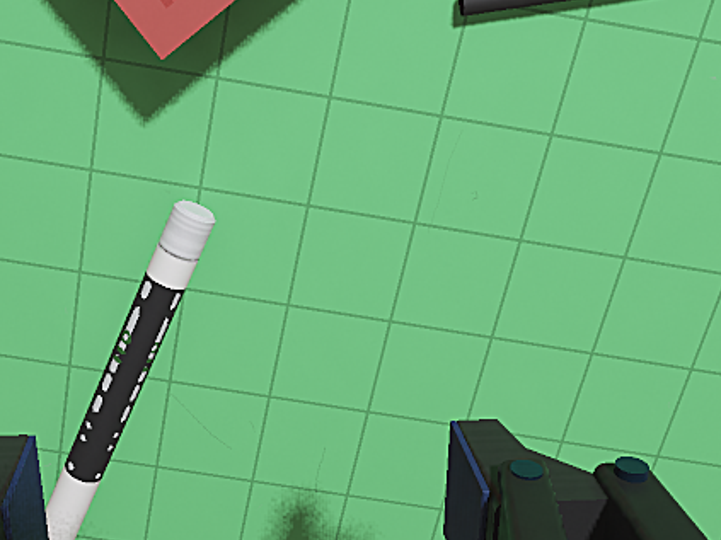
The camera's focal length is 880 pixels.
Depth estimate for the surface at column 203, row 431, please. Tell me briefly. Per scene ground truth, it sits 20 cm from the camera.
The depth is 20 cm.
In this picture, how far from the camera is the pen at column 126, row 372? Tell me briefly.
The depth is 18.3 cm.
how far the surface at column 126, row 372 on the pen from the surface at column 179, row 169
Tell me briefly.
It comes to 4.5 cm.
